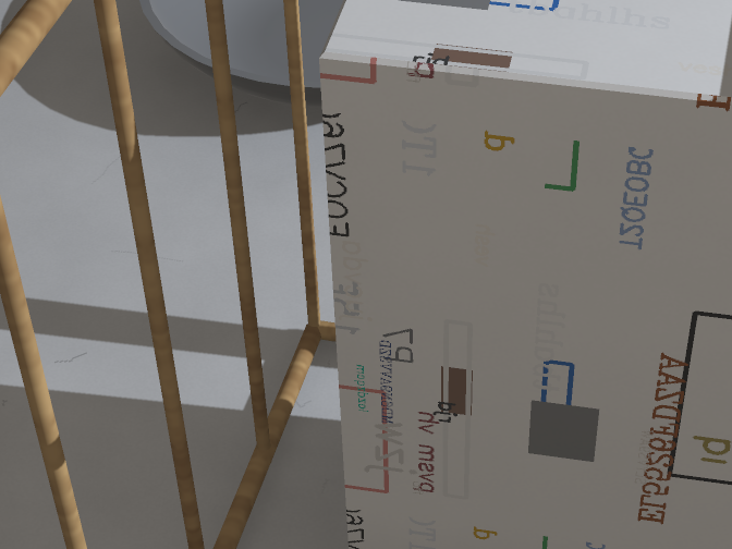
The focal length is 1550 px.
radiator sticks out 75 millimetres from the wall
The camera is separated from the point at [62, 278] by 448 millimetres.
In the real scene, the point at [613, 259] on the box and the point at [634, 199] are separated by 14 millimetres, point to point.
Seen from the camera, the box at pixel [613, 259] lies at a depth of 270 millimetres.
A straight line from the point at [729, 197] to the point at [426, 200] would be 52 millimetres long.
